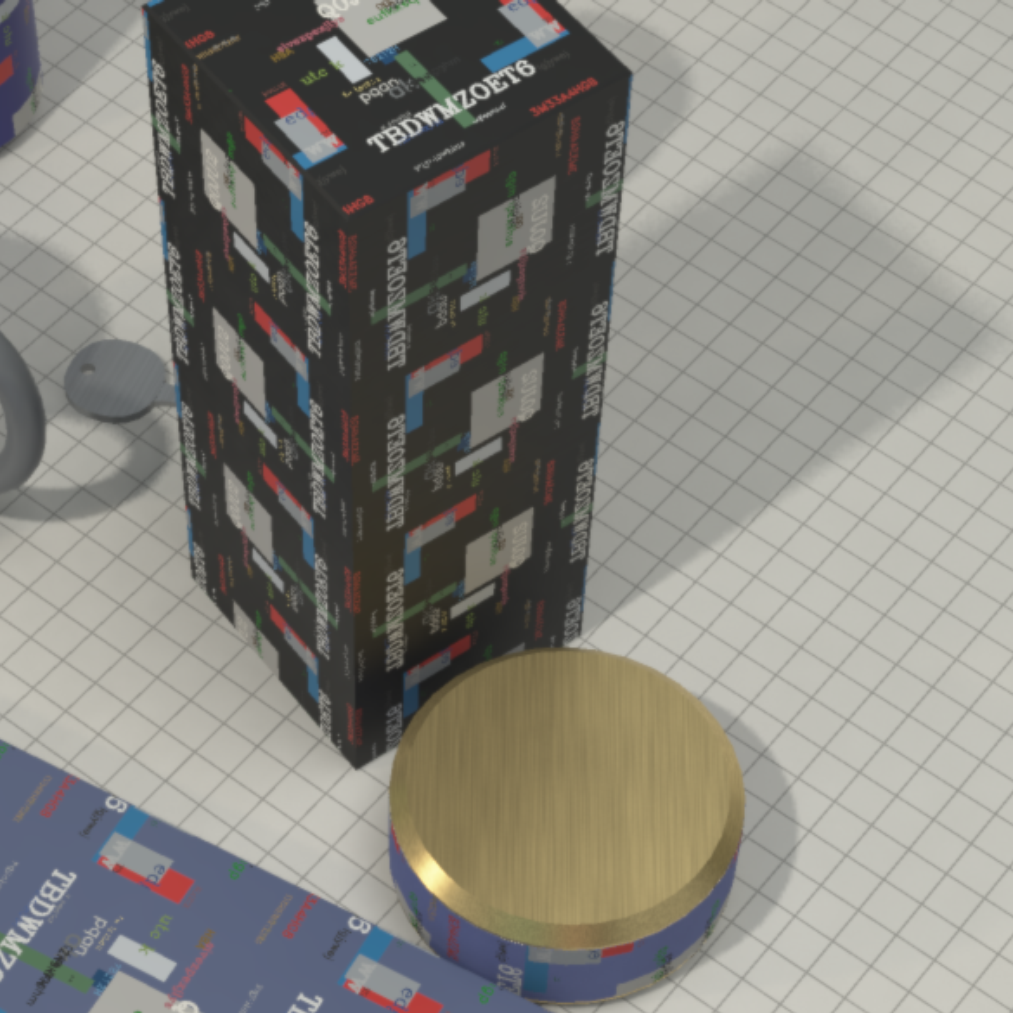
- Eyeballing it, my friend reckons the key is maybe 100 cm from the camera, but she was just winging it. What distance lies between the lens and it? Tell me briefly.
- The camera is separated from the key by 83.4 cm.
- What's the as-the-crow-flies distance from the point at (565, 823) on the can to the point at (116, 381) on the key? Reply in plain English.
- Straight-line distance, the point at (565, 823) on the can to the point at (116, 381) on the key: 20 cm.
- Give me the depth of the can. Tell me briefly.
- The scene depth at the can is 72.3 cm.
